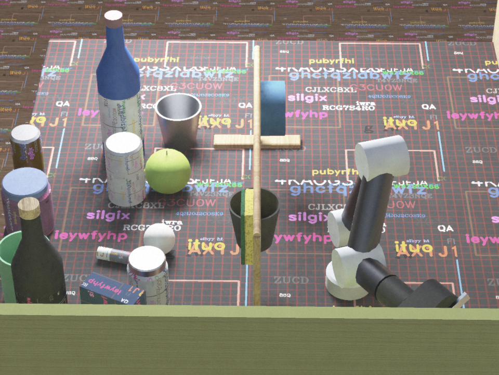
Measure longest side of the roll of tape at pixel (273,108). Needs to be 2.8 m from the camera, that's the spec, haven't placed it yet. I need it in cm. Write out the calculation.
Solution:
Distance ≈ 236.1 cm
Opposite edges: (273, 81), (273, 135)
Size in pixels = 135 - 81 = 54 px
Focal length ≈ 1370 px
True size = distance · size in pixels / focal length = 236.1 · 54 / 1370 = 9.3 cm
